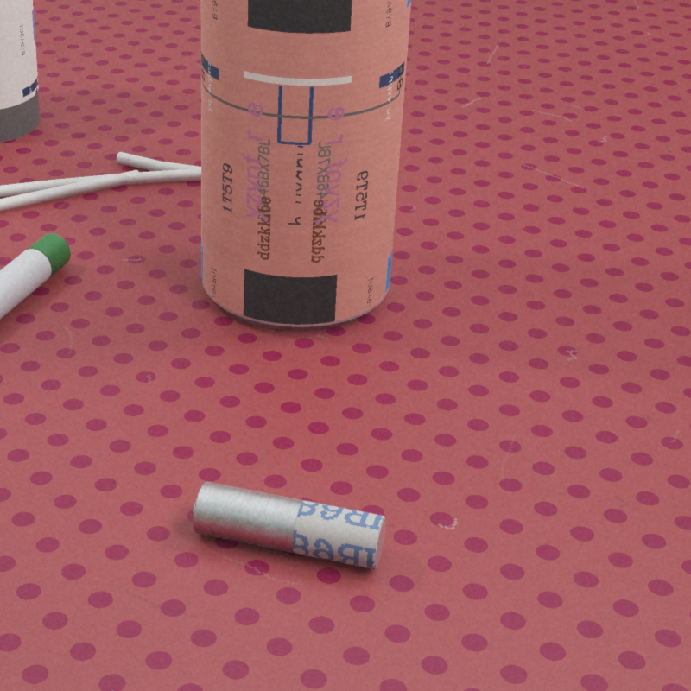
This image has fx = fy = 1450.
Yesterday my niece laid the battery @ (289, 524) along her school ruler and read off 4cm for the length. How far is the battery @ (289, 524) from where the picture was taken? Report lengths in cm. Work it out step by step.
Physical size ≈ 4.0 cm (as stated)
Edges: (195, 505), (383, 543)
Apparent size = √((383 - 195)² + (543 - 505)²) = 192 px
Depth = focal length · physical size / apparent size = 1450 · 4.0 / 192 = 30.2 cm
